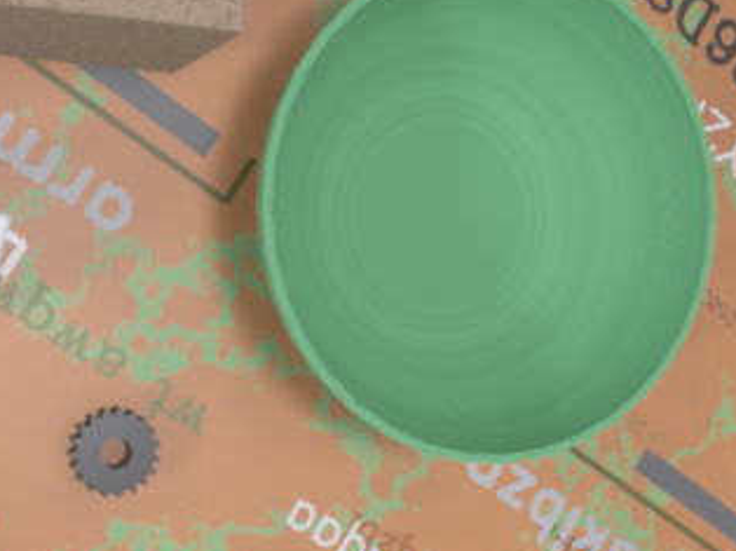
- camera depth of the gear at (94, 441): 0.389m
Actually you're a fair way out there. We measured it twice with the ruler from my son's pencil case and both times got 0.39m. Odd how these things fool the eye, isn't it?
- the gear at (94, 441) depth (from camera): 0.39m
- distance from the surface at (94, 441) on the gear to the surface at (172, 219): 0.075m
